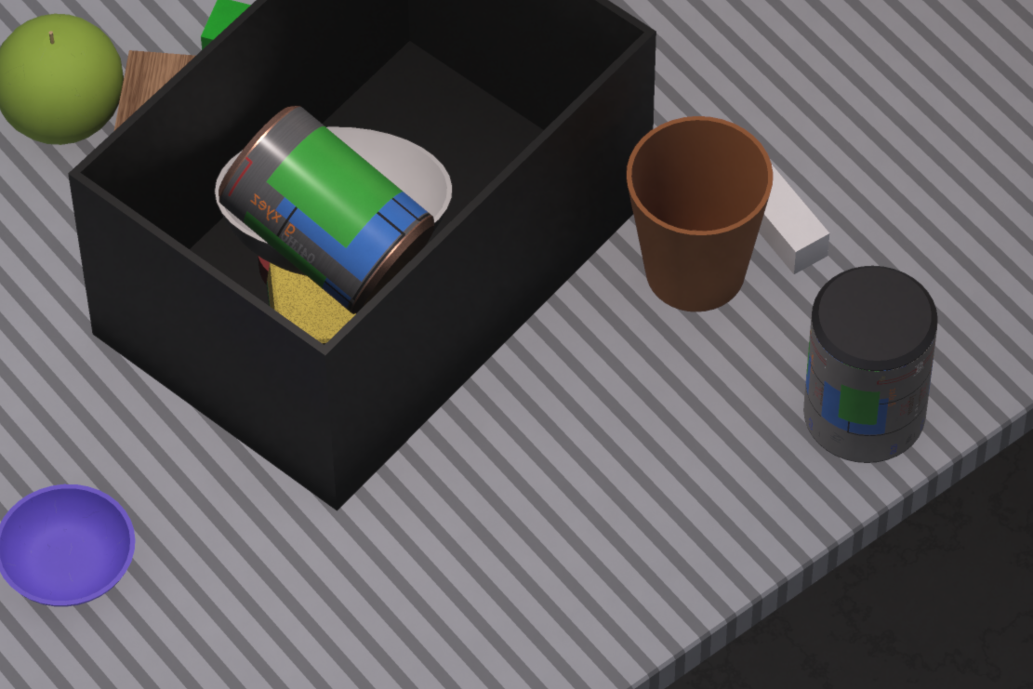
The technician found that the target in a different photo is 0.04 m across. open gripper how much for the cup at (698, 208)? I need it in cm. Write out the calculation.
Depth ≈ 274.8 cm
Opposite edges: (629, 193), (758, 231)
Span in the image = √((758 - 629)² + (231 - 193)²) = 134 px
Focal length ≈ 4550 px
Real span = depth × span in the image / focal length = 274.8 × 134 / 4550 = 8.1 cm
